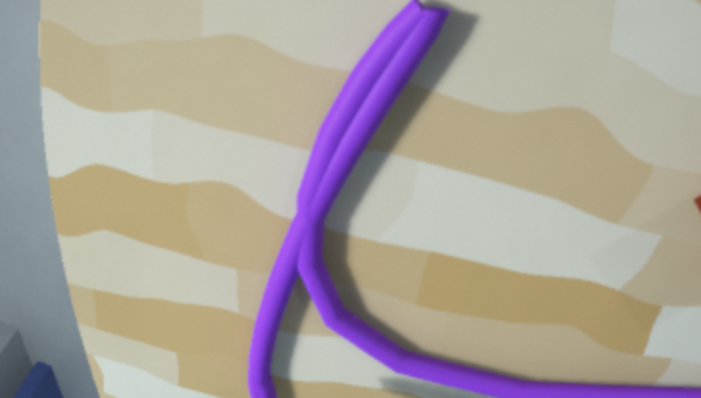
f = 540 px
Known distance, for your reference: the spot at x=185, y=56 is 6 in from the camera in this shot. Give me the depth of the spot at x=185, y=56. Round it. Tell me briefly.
The stated value is 6 in.
